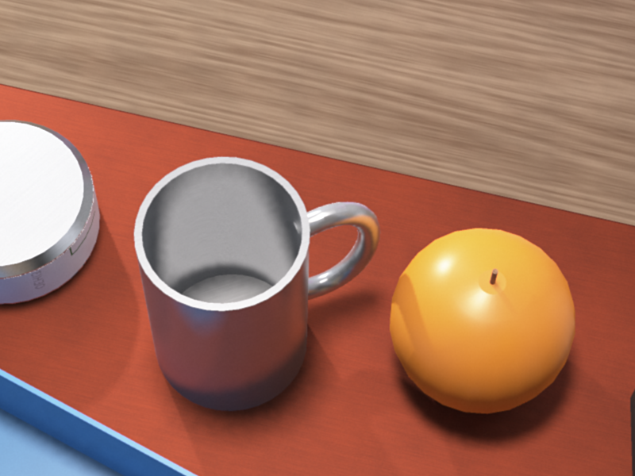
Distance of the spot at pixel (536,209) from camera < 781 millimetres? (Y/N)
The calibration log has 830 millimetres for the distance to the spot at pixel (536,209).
N
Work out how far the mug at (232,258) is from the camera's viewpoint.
about 786 millimetres
